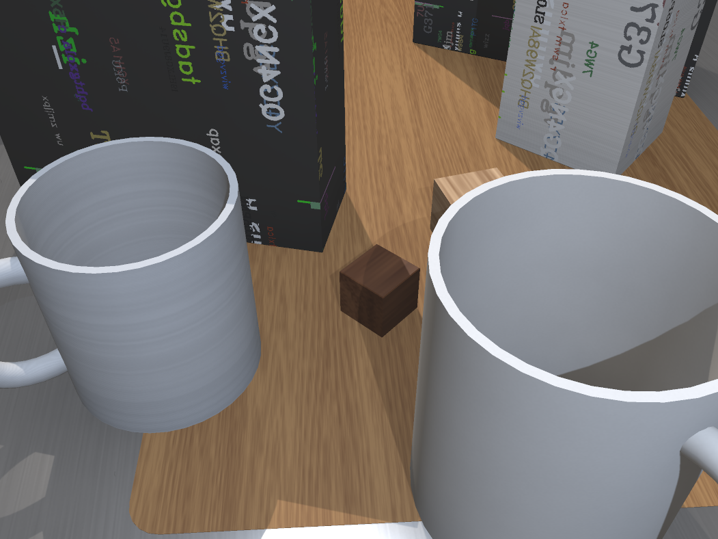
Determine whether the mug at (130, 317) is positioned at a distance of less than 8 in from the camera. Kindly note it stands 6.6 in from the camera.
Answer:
yes
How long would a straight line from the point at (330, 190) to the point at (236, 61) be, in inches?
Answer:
2.4 in
